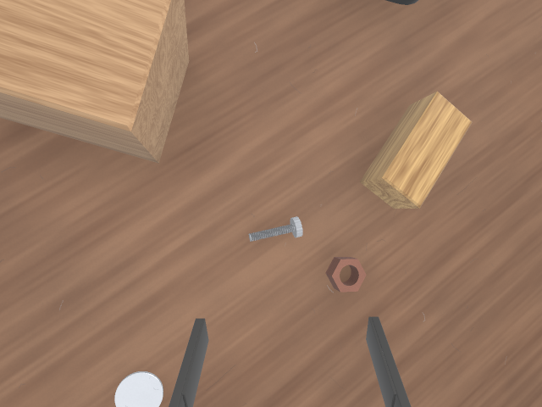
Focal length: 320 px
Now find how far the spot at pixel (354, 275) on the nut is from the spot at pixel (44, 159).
0.184 m.
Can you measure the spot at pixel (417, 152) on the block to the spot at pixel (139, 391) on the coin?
0.201 m.
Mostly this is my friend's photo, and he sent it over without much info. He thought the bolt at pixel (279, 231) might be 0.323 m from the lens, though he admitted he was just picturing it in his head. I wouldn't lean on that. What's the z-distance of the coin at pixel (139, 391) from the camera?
0.174 m.
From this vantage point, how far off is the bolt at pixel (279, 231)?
0.186 m.
